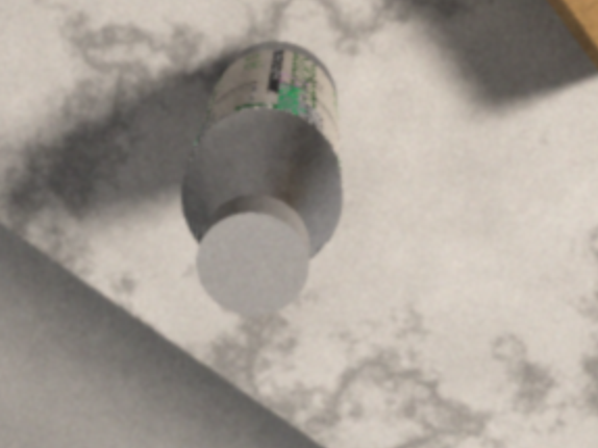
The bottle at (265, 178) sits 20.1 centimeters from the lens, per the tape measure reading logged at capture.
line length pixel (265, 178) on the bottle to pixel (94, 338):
64.6 centimeters
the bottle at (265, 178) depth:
20.1 centimeters
